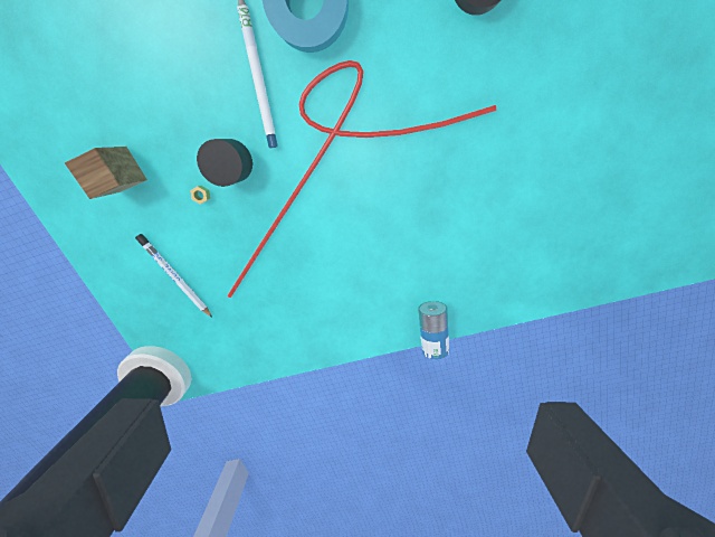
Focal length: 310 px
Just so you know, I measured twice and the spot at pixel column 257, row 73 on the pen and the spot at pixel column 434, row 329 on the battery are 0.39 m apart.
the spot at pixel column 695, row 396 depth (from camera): 1.5 m
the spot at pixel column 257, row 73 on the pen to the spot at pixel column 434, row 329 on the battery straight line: 0.39 m
